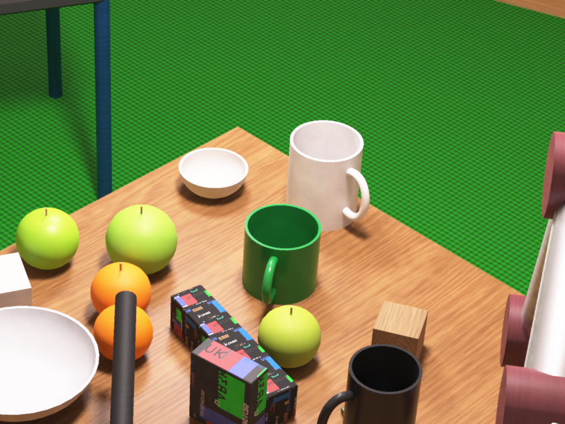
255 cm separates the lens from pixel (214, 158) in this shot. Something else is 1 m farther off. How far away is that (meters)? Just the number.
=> 3.55
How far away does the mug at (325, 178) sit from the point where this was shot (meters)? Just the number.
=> 2.39
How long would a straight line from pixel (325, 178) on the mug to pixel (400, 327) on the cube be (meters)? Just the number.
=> 0.31
